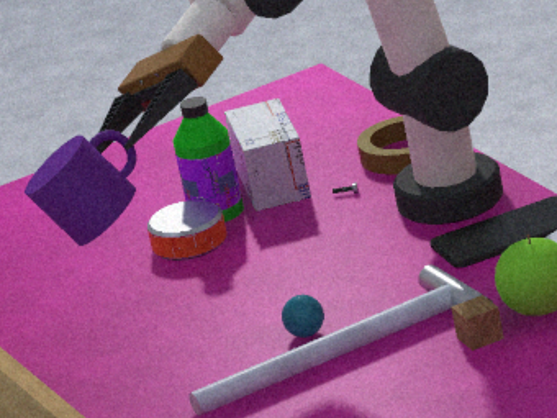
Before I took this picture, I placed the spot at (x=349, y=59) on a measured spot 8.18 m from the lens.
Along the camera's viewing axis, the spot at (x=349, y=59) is 8.18 m out.
